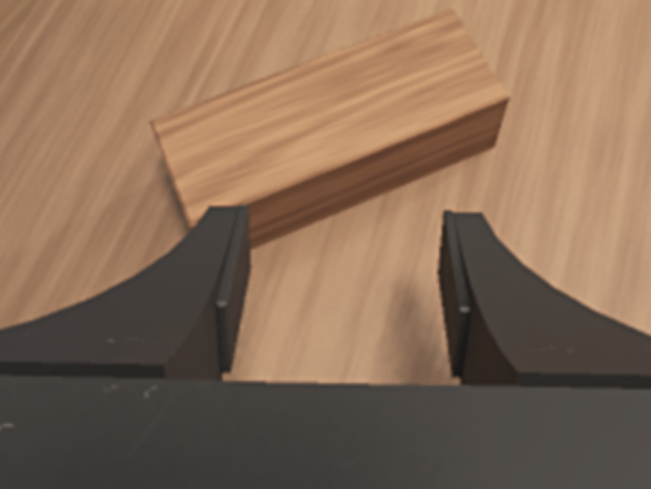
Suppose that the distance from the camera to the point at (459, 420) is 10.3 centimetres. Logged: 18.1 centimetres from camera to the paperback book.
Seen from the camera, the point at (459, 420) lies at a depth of 10.3 centimetres.
